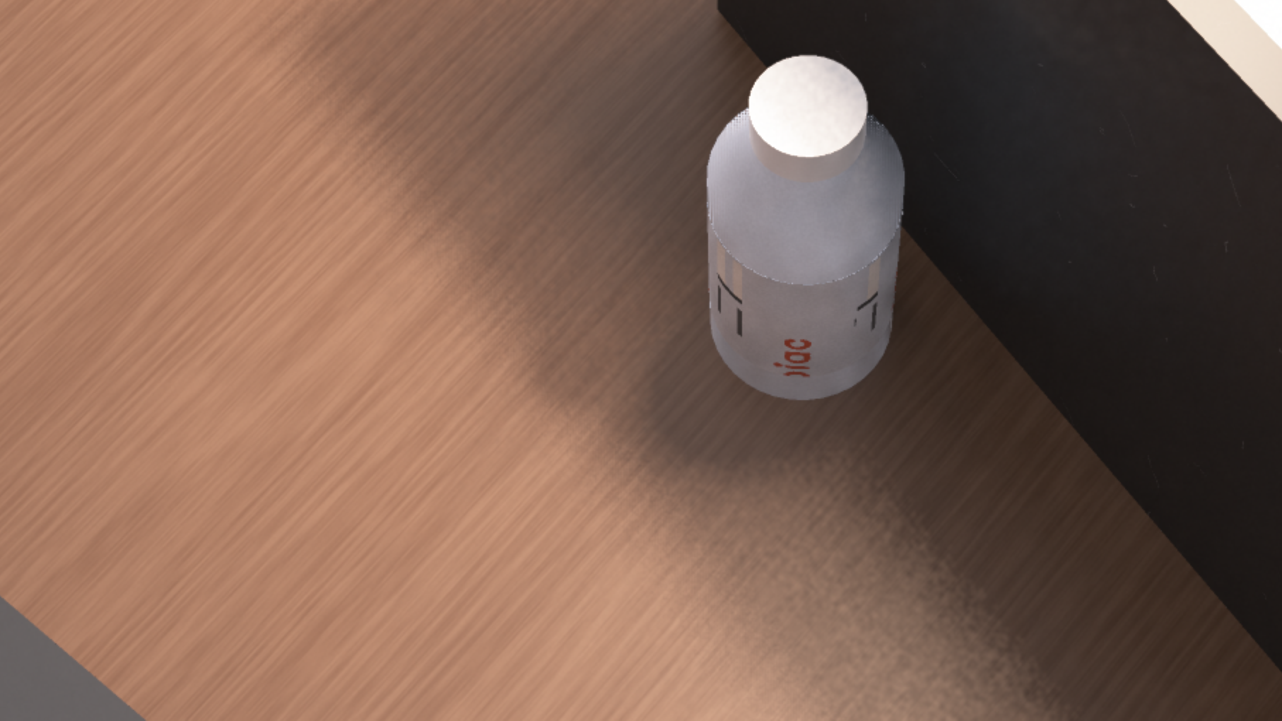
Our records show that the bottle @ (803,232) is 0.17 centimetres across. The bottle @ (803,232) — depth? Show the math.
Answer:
0.17 centimetres can't be right, so I'll go by the picture.
Actual size ≈ 5.0 cm
Edge pixels: (708, 227), (899, 227)
Apparent size = 899 - 708 = 191 px
Focal length ≈ 3060 px
Distance = focal length × actual size / apparent size = 3060 × 5.0 / 191 = 80.1 cm
